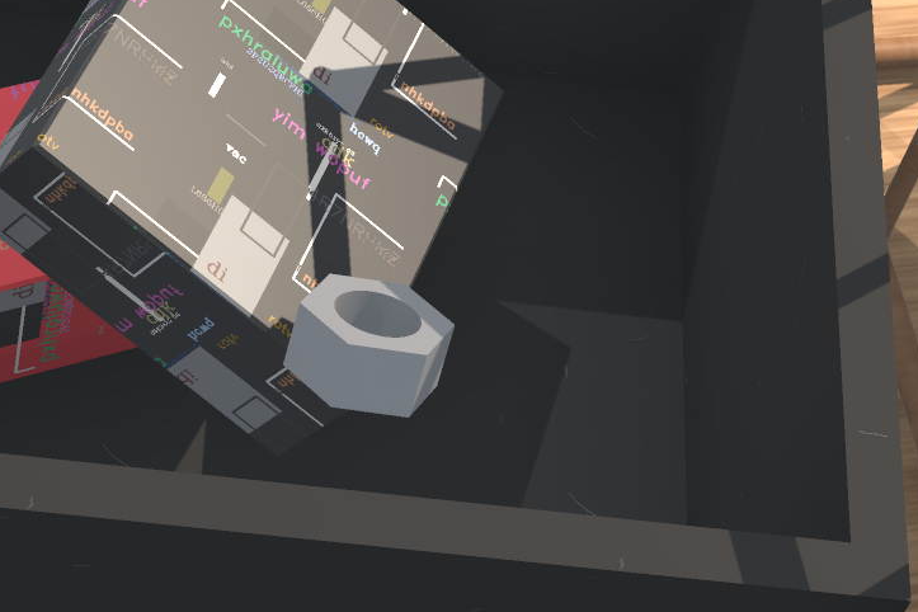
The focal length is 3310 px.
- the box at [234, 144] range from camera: 630 millimeters.
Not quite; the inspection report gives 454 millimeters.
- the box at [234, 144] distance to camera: 454 millimeters.
